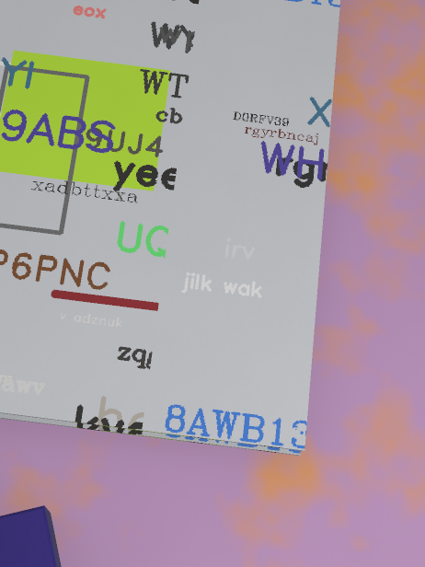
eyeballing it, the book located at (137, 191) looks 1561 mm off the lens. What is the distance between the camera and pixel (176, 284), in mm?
291 mm
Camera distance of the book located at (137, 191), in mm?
300 mm
